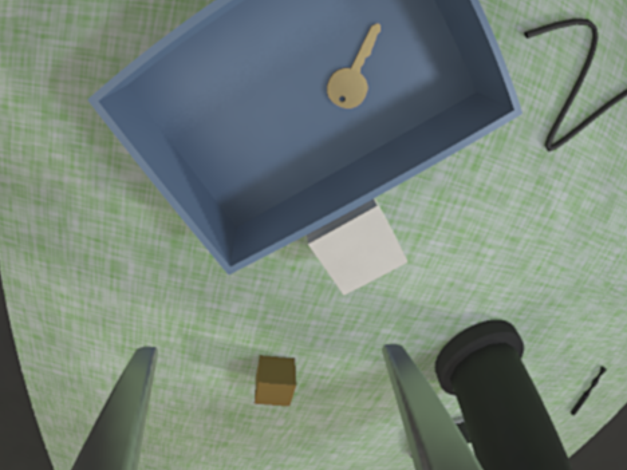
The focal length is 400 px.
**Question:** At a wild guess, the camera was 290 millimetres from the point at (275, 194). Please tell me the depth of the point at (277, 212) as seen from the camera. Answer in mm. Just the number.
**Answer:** 248

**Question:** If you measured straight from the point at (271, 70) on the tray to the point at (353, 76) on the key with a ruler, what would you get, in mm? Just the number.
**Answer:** 47

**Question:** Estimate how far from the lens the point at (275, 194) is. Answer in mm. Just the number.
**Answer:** 254

